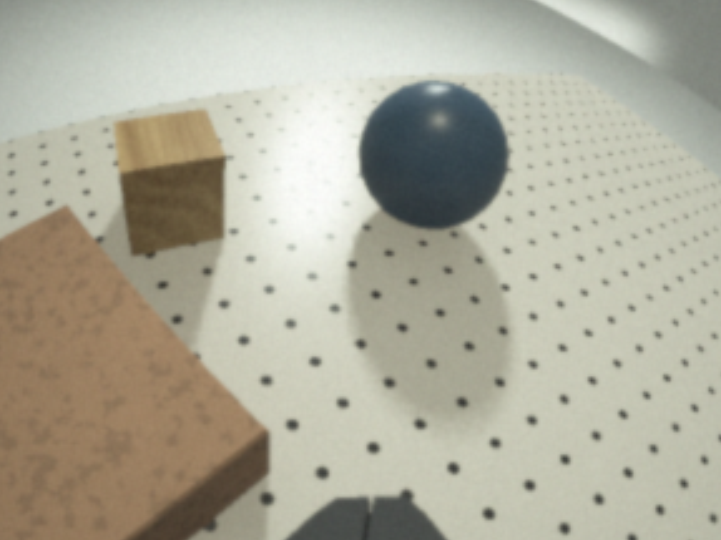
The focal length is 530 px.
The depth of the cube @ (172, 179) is 15.9 centimetres.
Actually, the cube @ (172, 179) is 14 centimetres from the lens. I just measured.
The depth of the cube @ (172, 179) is 14 centimetres.
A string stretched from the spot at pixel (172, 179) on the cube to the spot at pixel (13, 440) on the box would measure 8.1 centimetres.
